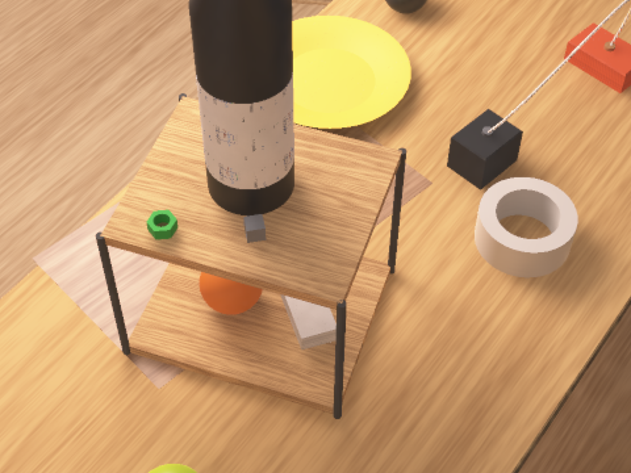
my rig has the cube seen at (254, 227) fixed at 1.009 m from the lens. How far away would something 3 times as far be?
3.027 m
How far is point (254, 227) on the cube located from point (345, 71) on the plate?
0.487 m
